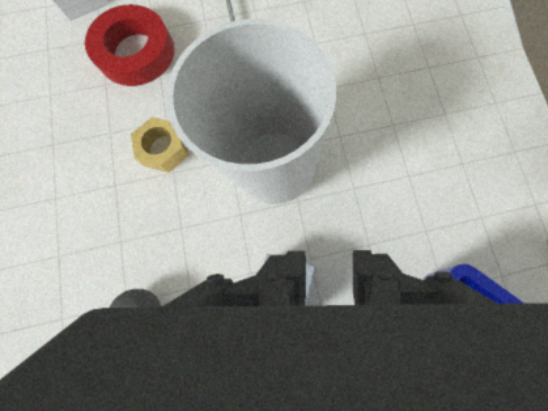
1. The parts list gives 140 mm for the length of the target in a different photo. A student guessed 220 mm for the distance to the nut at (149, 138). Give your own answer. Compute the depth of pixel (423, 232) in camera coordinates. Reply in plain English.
It's roughly 283 mm from the lens.
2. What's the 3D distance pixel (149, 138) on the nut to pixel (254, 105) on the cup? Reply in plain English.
It's about 87 mm.
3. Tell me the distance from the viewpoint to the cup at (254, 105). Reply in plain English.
Close to 269 mm.
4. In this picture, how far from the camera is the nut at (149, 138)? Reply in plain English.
That's 311 mm.
